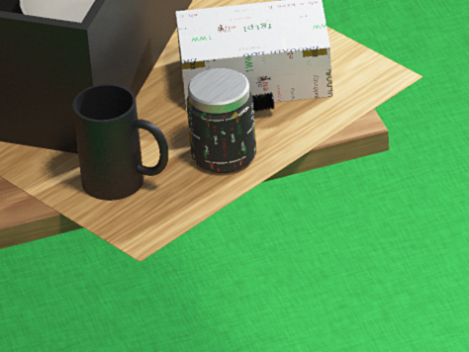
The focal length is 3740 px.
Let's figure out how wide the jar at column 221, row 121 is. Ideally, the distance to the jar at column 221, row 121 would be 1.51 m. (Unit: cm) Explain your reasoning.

Distance ≈ 396.9 cm
Opposite edges: (188, 123), (254, 118)
Size in pixels = √((254 − 188)² + (123 − 118)²) = 66 px
Actual size = distance × size in pixels ÷ focal length = 396.9 × 66 ÷ 3740 = 7.0 cm
